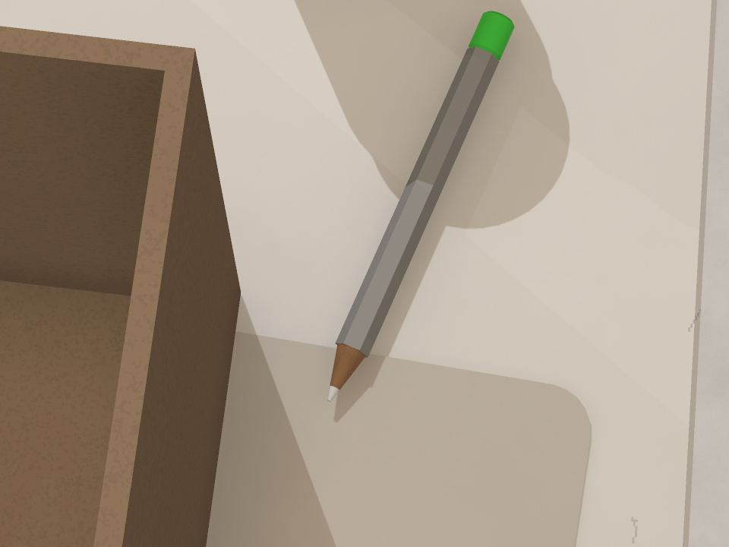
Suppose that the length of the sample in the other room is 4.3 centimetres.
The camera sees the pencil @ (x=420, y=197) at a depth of 75.1 centimetres.
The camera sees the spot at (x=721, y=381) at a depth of 161.4 centimetres.
